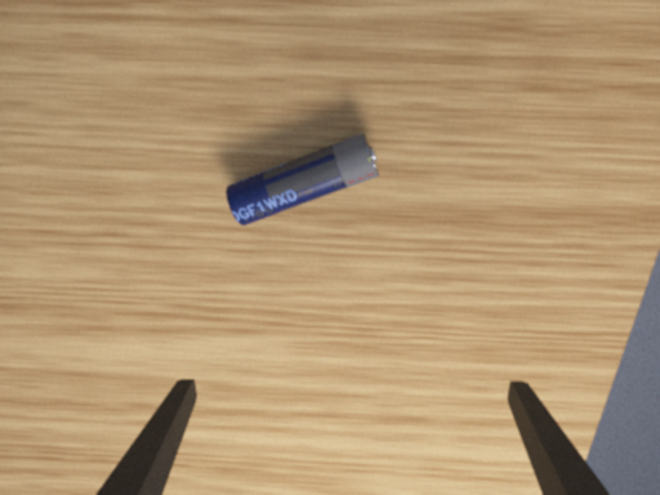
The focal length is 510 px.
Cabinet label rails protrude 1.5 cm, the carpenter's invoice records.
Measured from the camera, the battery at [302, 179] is 22.8 cm away.
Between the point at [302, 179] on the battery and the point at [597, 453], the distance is 134.9 cm.
